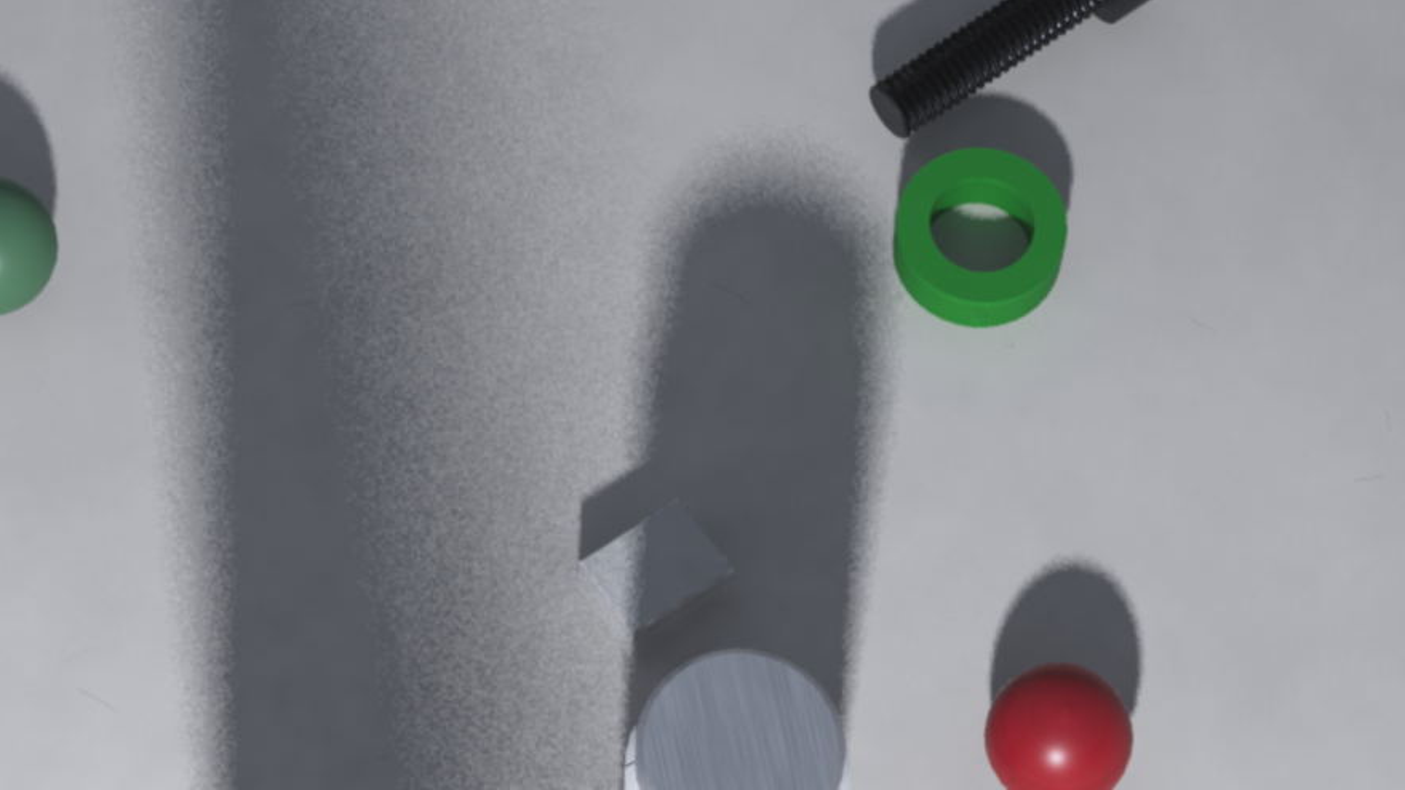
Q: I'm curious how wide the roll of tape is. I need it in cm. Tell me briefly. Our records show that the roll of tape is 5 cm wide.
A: 5 cm
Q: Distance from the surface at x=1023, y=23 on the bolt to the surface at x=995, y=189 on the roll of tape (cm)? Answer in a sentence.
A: It comes to 5 cm.
